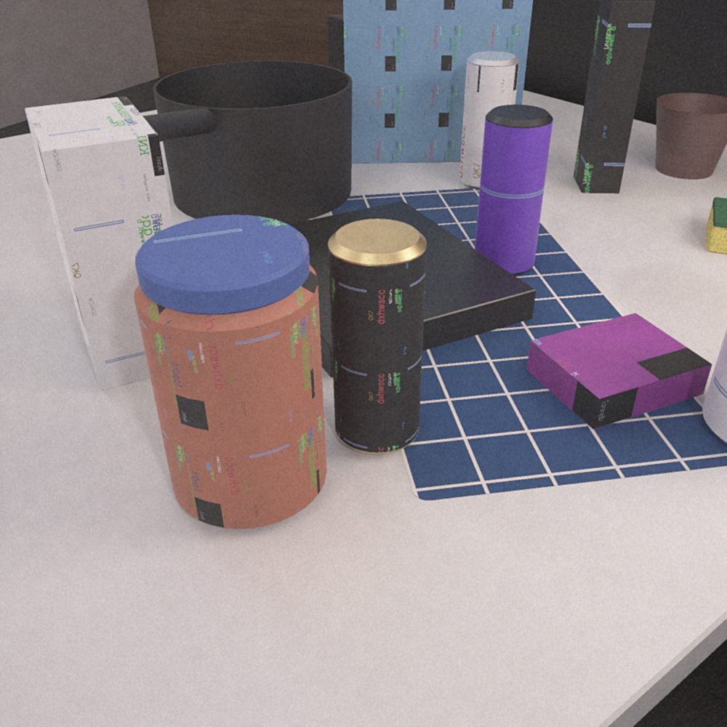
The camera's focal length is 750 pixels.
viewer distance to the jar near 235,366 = 342 mm
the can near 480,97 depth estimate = 765 mm
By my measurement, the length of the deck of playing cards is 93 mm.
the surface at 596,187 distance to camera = 806 mm
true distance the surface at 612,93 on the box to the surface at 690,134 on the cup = 121 mm
